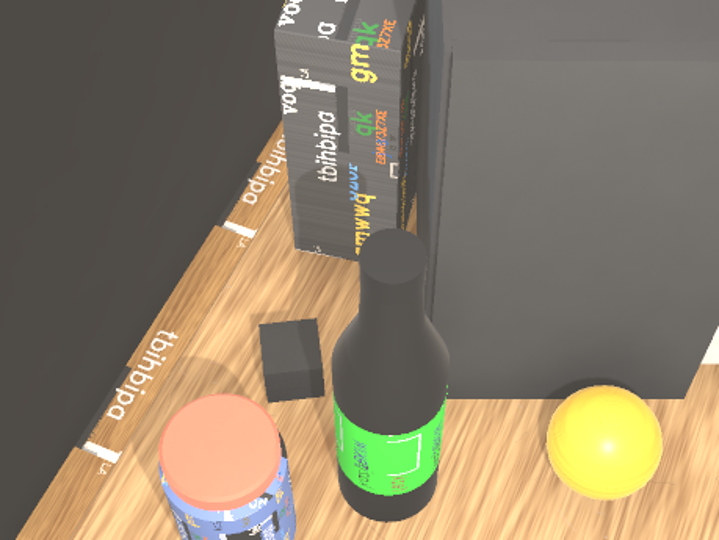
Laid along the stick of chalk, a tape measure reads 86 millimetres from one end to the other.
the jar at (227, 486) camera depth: 579 millimetres.
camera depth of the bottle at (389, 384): 560 millimetres.
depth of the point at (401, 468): 626 millimetres.
